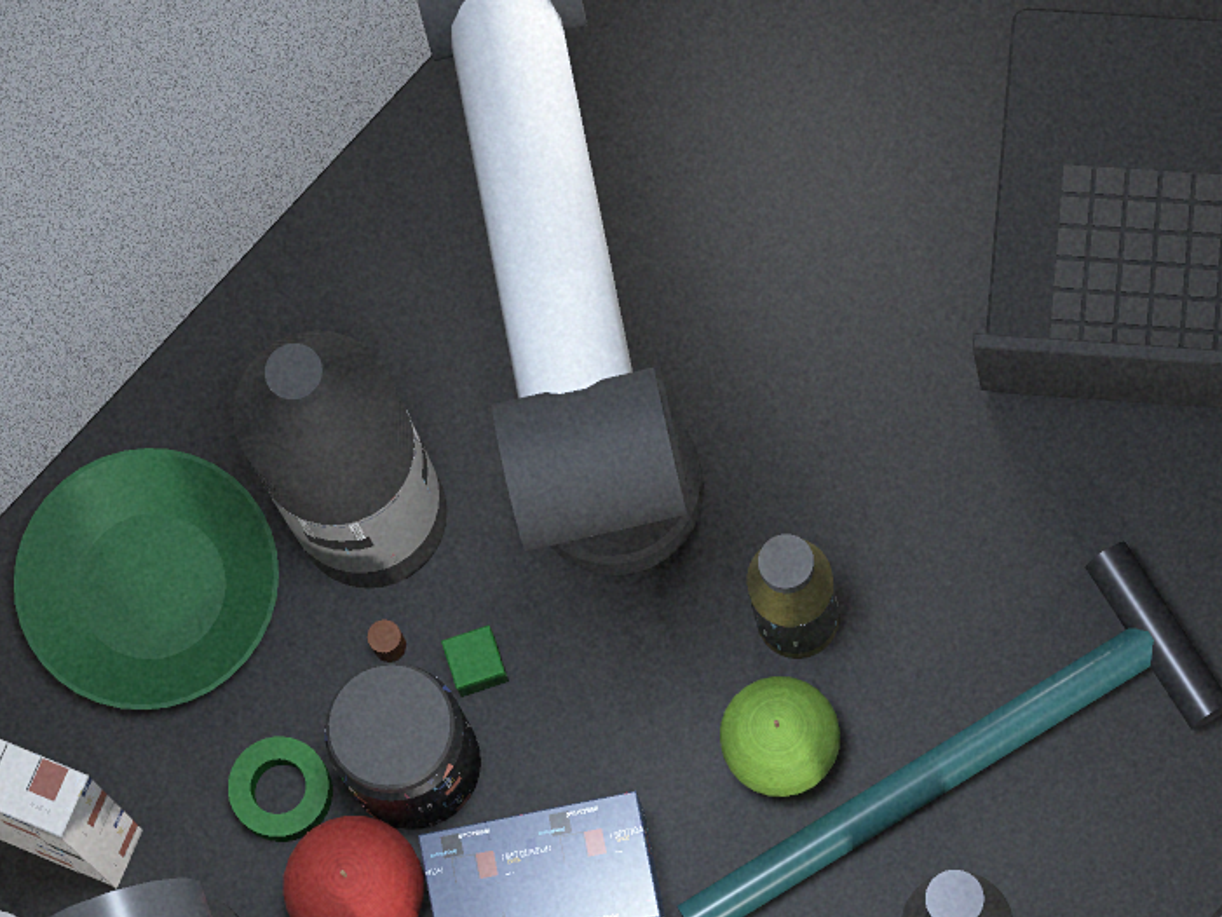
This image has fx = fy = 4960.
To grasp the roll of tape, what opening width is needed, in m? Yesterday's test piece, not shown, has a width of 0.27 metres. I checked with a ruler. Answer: 0.06 metres
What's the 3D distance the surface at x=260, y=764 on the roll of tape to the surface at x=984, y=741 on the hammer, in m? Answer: 0.41 metres
